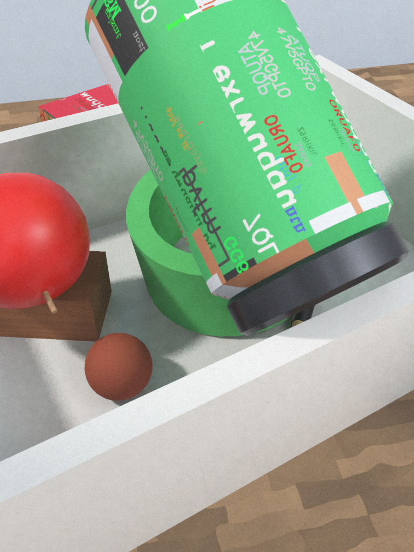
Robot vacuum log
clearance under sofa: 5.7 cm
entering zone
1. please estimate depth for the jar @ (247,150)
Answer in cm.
17.8 cm
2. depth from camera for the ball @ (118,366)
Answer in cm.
23.8 cm
